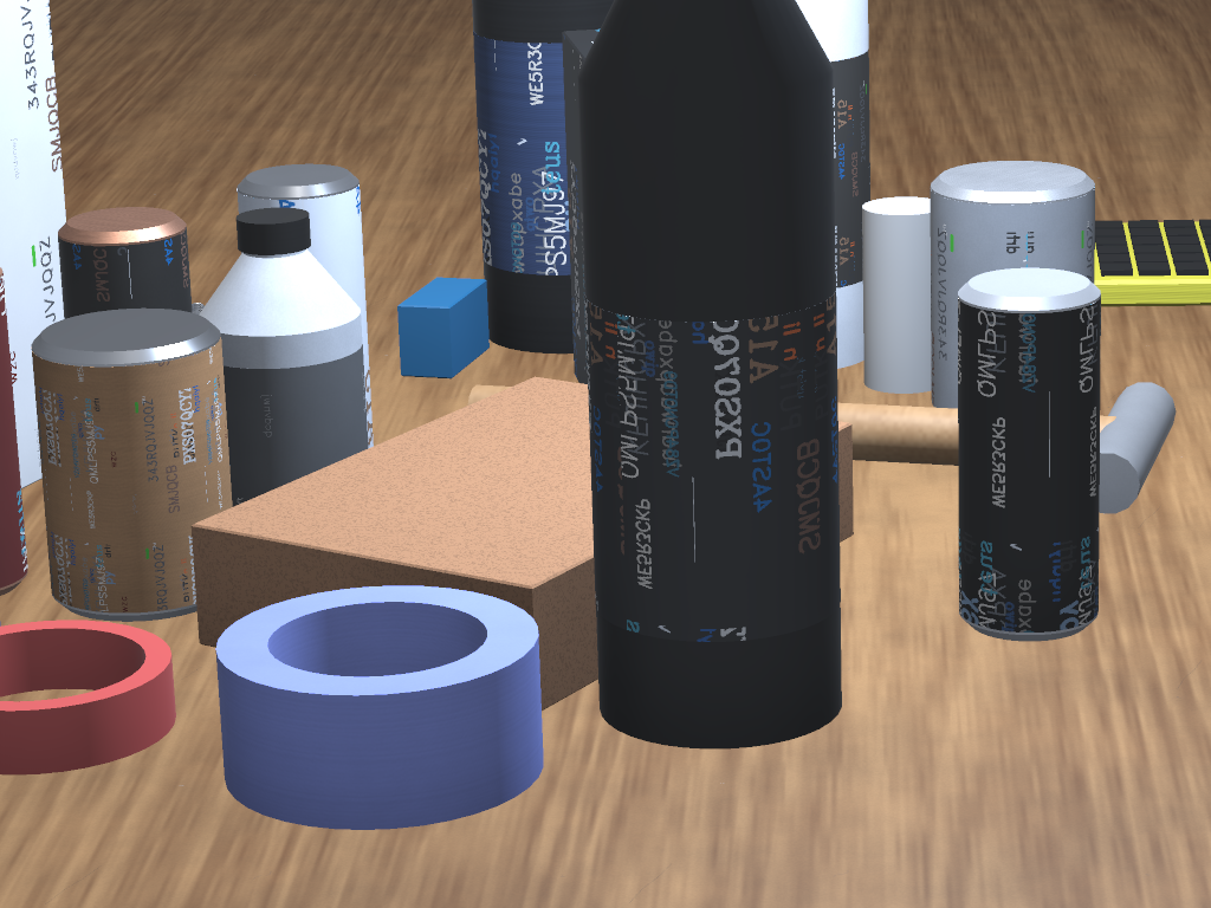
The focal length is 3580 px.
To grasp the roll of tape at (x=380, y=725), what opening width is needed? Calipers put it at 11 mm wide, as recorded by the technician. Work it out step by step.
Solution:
11 mm can't be right, so I'll go by the picture.
Depth ≈ 122.3 cm
Edges: (220, 715), (540, 700)
Size in the image = √((540 - 220)² + (715 - 700)²) = 320 px
Physical size = depth · size in the image / focal length = 122.3 · 320 / 3580 = 10.9 cm
